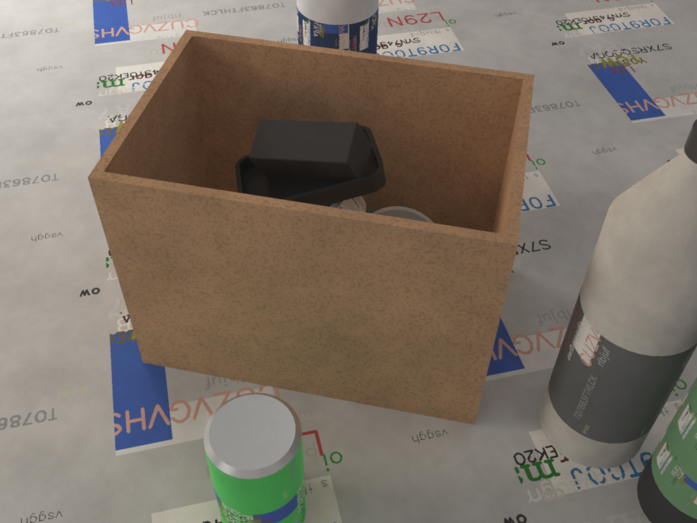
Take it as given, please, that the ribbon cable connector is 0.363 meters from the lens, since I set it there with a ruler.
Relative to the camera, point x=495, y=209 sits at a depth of 0.753 meters.
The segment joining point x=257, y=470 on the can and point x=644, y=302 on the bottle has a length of 0.271 meters.
